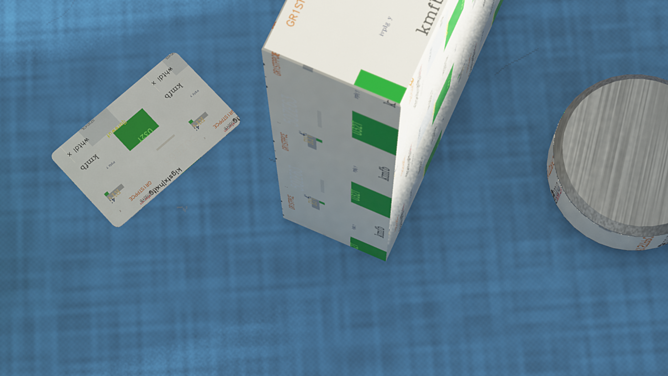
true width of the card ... 0.054 m
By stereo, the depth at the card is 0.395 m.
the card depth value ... 0.395 m
